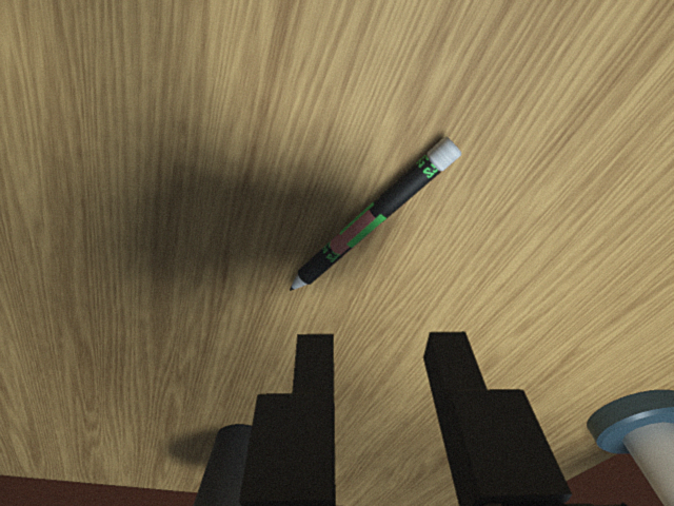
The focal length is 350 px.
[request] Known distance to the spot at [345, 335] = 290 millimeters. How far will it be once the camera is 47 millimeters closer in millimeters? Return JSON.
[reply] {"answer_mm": 243}
